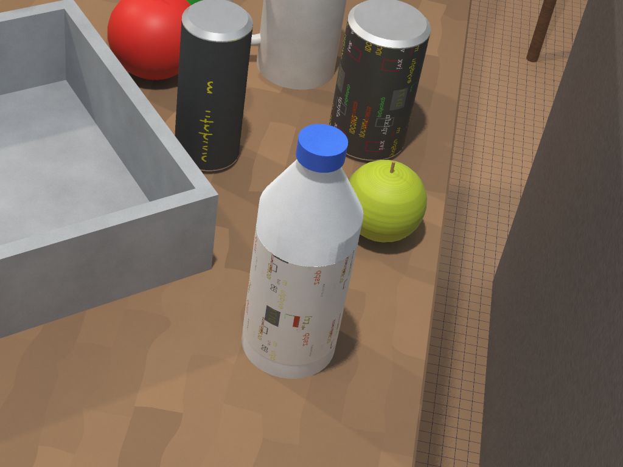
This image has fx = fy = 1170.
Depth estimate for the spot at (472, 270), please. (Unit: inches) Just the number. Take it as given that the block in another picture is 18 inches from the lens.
88.7
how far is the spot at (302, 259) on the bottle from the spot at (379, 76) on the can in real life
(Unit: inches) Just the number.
9.6
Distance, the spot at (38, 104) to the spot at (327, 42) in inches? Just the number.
9.9
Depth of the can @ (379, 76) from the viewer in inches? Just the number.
36
